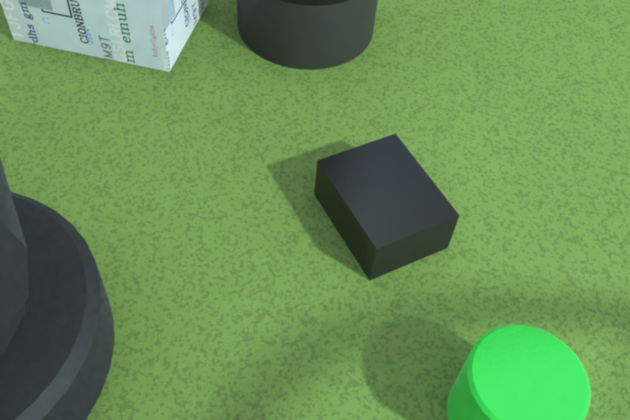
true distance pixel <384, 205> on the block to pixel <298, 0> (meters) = 0.116
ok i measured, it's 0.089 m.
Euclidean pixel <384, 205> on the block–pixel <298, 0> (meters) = 0.089
